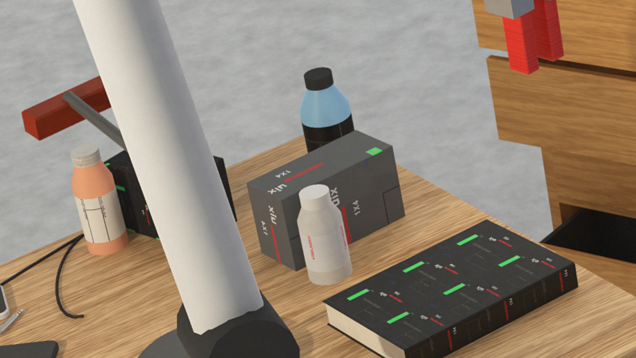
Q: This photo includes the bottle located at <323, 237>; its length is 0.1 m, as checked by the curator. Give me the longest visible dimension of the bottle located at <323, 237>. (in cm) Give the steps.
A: Real span ≈ 10.0 cm (as stated)
There's nothing to calculate: the length is 10.0 cm.
